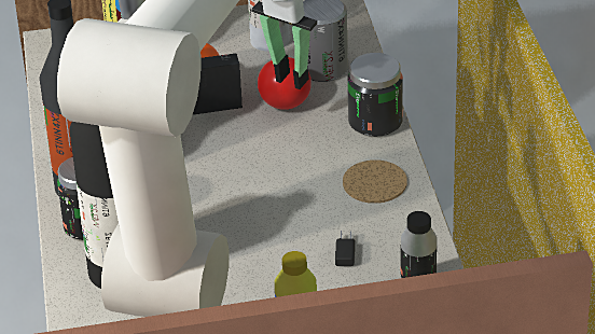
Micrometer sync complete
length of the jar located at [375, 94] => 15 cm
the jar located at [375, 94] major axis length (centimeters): 15
